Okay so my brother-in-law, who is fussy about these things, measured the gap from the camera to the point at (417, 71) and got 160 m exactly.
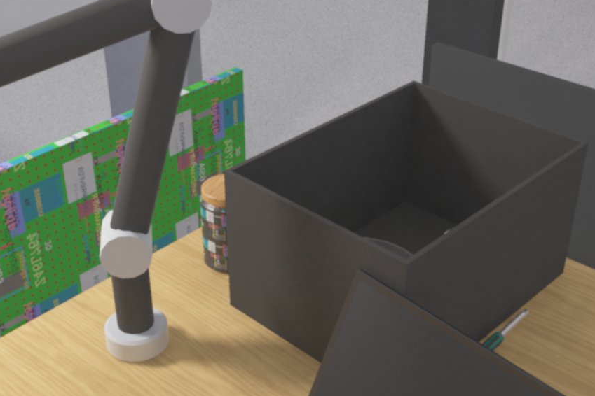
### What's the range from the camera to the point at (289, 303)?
46.1 inches

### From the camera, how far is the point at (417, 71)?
I think there's been a mix-up: it looks like 159.7 inches, not 160 m.

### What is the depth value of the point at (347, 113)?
51.4 inches

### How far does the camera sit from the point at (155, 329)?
46.3 inches

